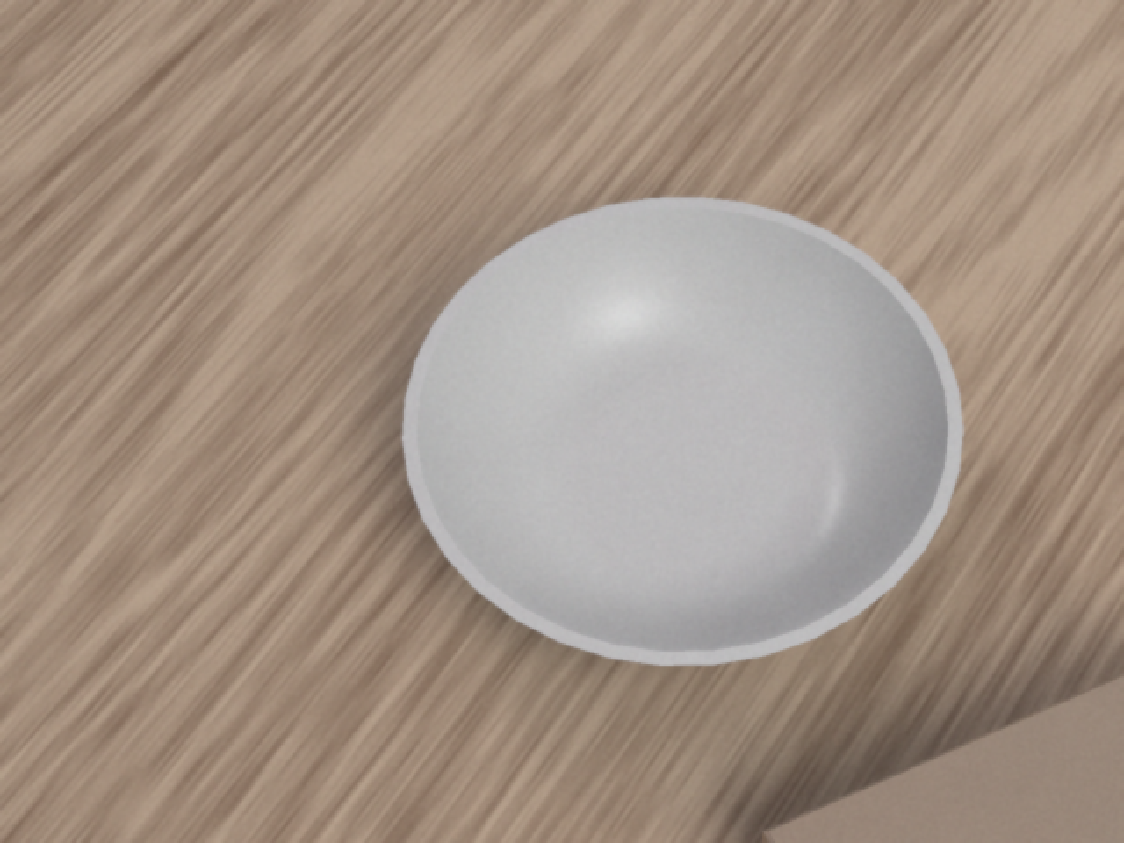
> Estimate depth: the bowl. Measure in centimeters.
Along the camera's viewing axis, the bowl is 46.2 cm out.
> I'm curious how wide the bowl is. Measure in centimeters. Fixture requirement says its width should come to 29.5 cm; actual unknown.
Edge to edge, the bowl spans 11.6 cm.
